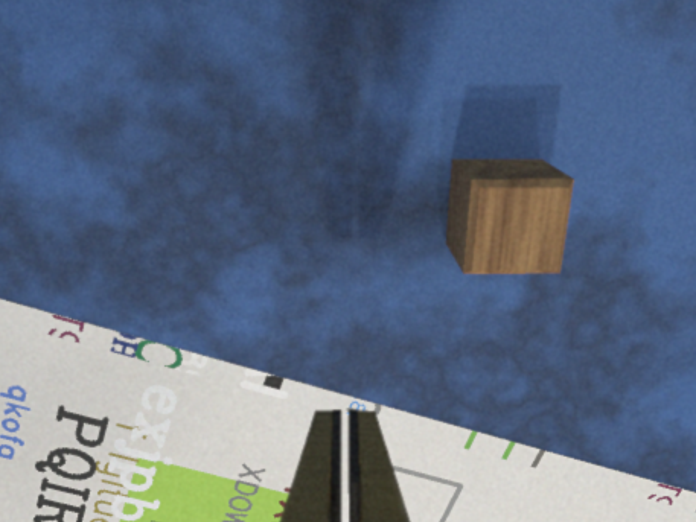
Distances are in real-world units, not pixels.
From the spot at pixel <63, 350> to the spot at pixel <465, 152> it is 9 centimeters.
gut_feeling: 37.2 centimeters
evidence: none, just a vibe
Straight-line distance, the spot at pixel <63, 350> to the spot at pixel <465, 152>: 9 centimeters.
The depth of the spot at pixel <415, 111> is 10.5 centimeters.
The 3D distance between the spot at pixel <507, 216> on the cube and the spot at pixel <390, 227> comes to 2.5 centimeters.
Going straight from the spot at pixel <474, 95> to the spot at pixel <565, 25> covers 1.9 centimeters.
